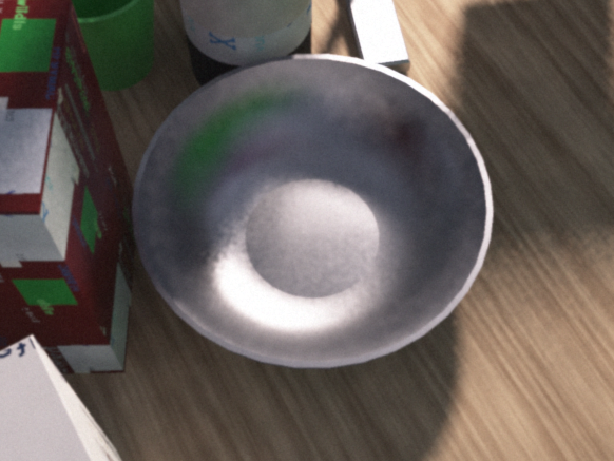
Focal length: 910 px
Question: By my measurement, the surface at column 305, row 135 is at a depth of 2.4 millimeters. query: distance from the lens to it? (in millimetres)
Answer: 2.4 millimeters can't be right. It looks like about 531 millimeters.

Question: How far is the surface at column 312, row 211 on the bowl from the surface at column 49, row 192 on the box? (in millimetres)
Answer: ~206 millimeters.

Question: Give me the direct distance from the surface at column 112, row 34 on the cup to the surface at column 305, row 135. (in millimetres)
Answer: ~122 millimeters.

